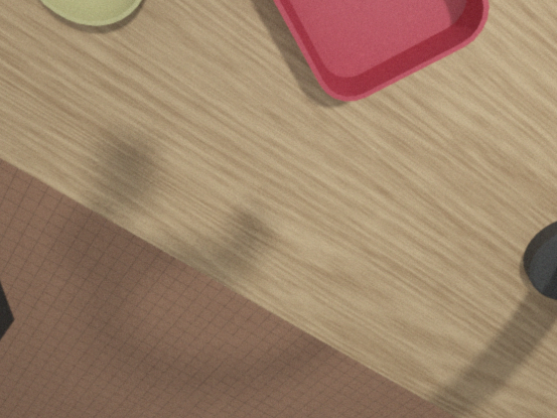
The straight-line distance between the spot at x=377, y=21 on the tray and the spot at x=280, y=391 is 57.2 inches.
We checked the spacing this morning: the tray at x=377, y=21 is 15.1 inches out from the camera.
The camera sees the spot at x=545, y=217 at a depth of 18.4 inches.
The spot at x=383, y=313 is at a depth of 21.4 inches.
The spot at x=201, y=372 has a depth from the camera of 63.6 inches.
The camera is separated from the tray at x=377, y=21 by 15.1 inches.
